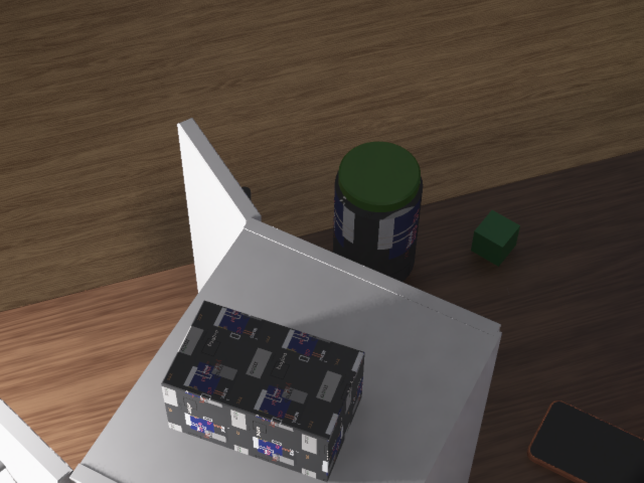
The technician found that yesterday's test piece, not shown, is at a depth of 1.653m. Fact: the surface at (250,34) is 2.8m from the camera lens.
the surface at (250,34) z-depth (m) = 2.8
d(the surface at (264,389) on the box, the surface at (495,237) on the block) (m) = 0.509
